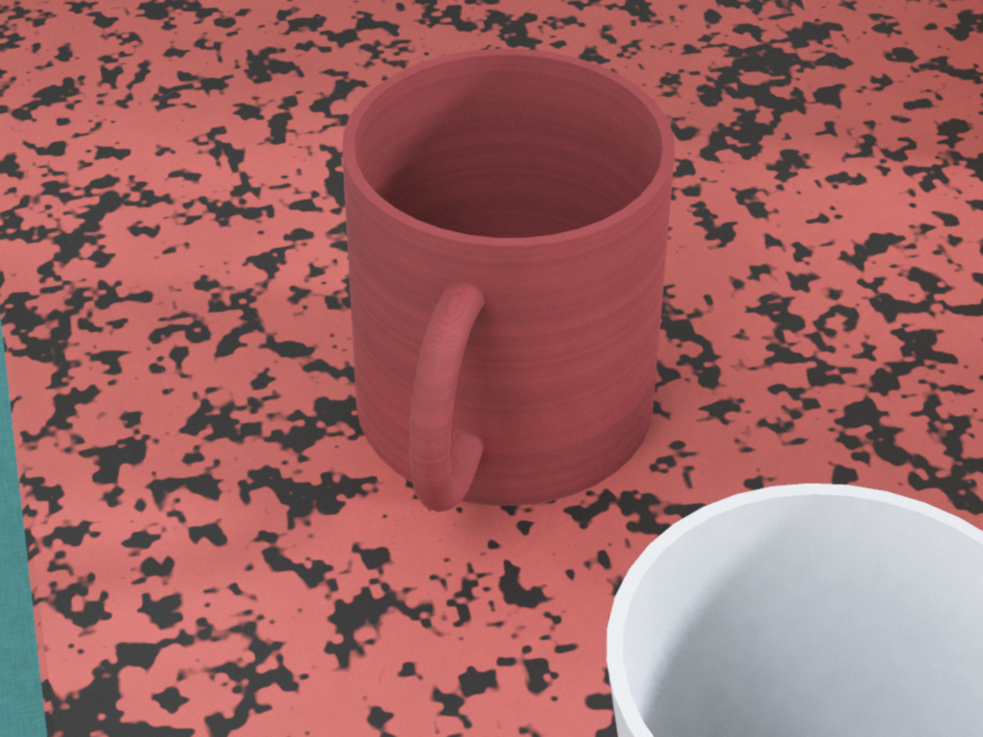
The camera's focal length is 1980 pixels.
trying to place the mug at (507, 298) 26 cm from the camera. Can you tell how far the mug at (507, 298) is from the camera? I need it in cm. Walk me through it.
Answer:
Real size ~ 8.2 cm
Edge pixels: (349, 287), (665, 269)
Size in pixels = sqrt((665 - 349)**2 + (287 - 269)**2) = 317 px
Depth = focal length * real size / size in pixels = 1980 * 8.2 / 317 = 51.2 cm
